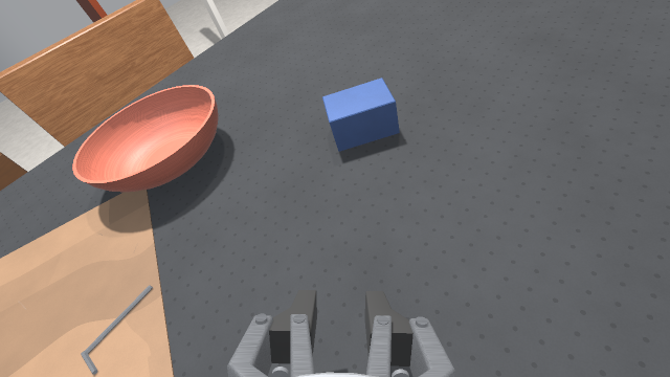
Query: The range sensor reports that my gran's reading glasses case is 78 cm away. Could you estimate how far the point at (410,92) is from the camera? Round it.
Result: 30 cm, roughly.
